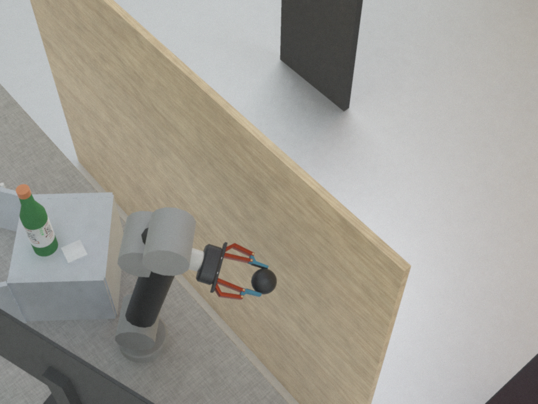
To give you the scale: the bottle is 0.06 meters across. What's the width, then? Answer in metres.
0.06 meters

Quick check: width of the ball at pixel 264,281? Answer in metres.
around 0.06 meters

